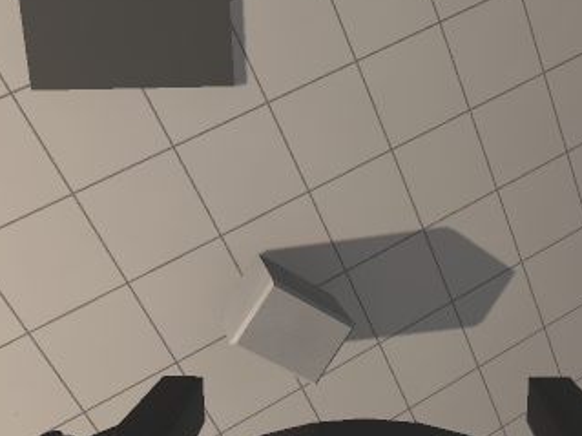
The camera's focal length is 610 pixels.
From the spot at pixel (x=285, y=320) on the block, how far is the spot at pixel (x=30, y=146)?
10.3cm
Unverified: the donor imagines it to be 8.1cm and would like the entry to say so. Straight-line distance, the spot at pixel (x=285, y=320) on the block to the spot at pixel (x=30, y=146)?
10.3cm
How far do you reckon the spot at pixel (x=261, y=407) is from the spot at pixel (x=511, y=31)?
18.5cm
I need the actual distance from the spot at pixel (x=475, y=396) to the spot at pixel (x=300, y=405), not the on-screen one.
8.4cm
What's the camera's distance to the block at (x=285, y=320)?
21cm
